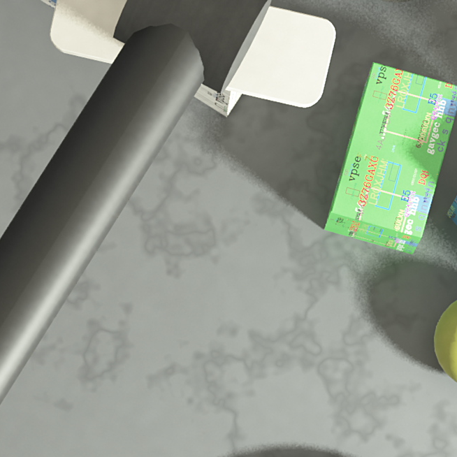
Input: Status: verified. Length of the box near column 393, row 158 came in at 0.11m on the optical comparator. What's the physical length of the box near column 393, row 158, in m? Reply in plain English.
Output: The span of the box near column 393, row 158 along its longest direction is 0.11m.
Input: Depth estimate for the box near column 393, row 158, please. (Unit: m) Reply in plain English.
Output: The scene depth at the box near column 393, row 158 is 2.04m.
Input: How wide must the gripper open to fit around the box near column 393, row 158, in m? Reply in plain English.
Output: Width-wise, the box near column 393, row 158 comes in at 0.06m.
